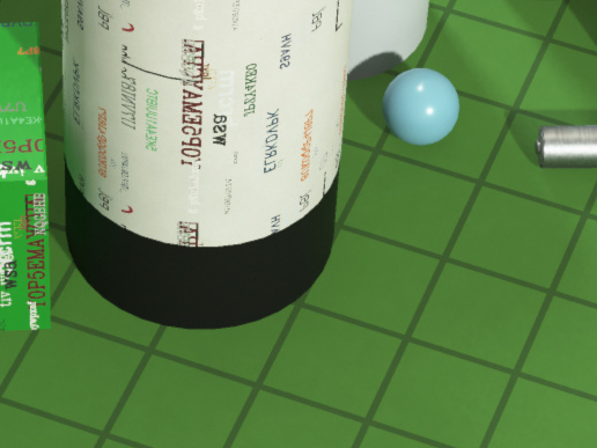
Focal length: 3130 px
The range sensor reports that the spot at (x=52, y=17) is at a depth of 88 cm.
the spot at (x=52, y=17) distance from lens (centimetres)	88
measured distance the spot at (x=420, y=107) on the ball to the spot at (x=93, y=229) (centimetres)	10
